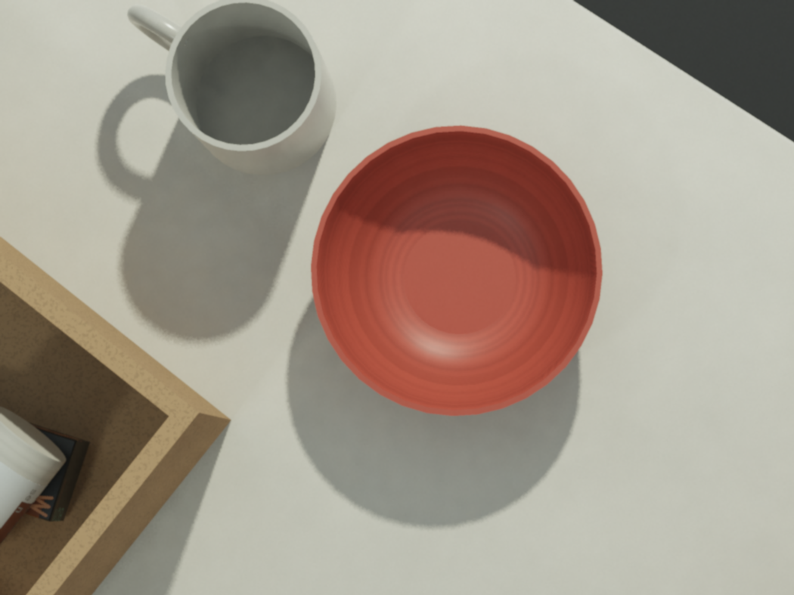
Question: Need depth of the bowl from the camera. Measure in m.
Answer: Estimated at 1.23 meters.

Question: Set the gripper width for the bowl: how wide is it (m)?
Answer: Approximately 0.15 meters.

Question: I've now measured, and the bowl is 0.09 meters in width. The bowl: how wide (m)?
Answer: It's 0.09 meters, as stated.

